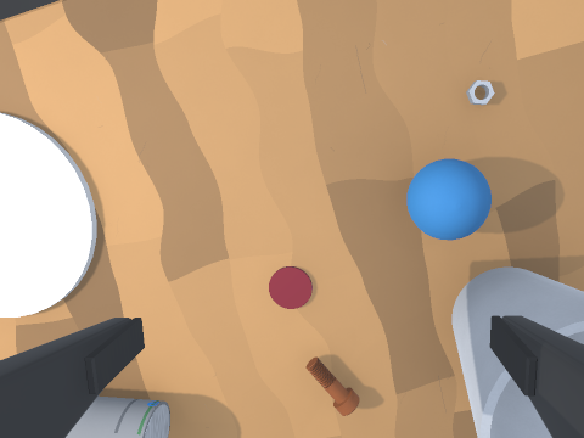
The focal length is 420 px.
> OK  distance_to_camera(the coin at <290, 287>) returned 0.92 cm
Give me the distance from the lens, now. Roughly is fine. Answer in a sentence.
About 21 cm, going by the photo. Is 0.92 cm a typo?
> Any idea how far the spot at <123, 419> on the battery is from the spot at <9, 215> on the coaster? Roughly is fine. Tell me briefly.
11 cm
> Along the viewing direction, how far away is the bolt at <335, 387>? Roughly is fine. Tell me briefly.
21 cm, roughly.
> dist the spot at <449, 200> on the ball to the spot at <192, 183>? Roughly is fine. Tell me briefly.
Around 12 cm, point to point.
